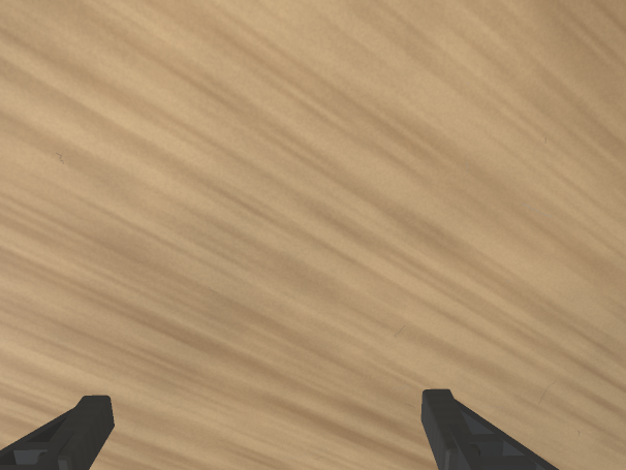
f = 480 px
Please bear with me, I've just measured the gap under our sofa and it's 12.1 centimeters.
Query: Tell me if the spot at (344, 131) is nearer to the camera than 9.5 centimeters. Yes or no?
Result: no
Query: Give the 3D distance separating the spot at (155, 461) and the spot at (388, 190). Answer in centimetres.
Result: 11.5 centimeters
